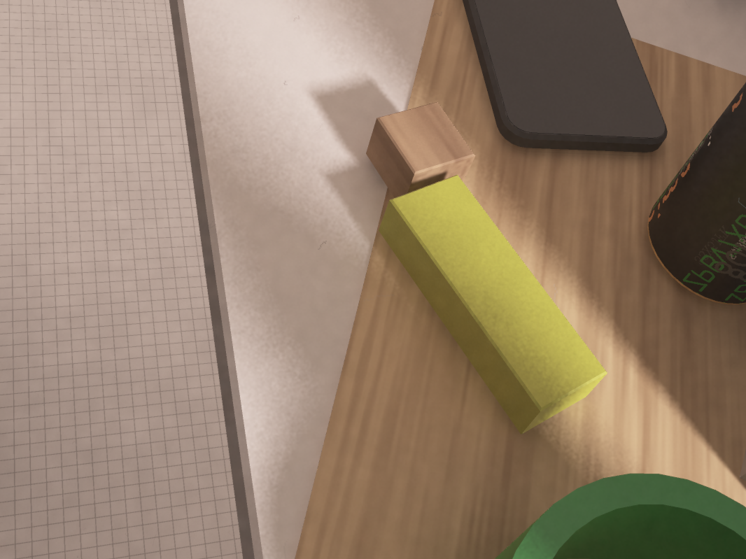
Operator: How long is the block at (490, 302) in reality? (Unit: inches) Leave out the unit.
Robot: 3.4
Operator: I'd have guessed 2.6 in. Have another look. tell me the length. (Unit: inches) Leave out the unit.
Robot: 3.4
